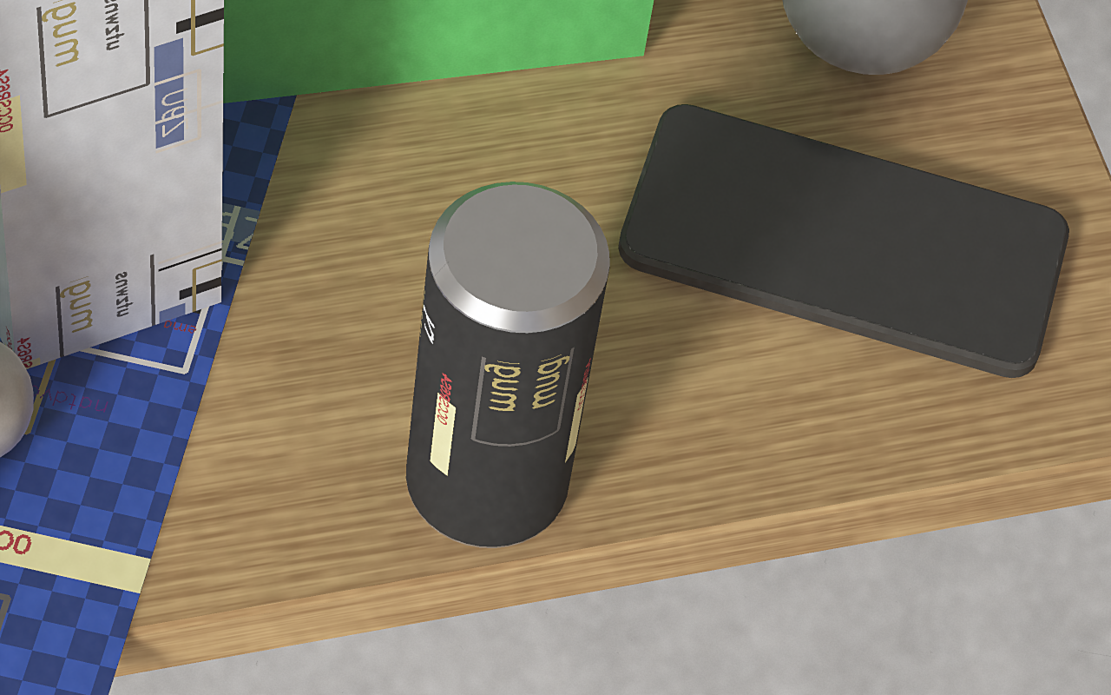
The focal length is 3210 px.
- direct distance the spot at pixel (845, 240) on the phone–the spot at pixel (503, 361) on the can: 20.6 centimeters.
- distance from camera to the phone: 110.2 centimeters.
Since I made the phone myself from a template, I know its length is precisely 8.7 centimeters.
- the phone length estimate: 8.7 centimeters.
